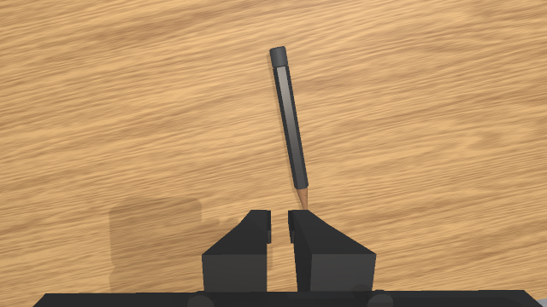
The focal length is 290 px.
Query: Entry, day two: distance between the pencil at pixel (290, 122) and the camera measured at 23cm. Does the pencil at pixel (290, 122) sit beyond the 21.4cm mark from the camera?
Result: Yes
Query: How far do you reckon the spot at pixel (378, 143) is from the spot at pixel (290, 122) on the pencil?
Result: 7.9cm
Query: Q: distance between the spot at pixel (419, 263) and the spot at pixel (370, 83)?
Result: 18.1cm
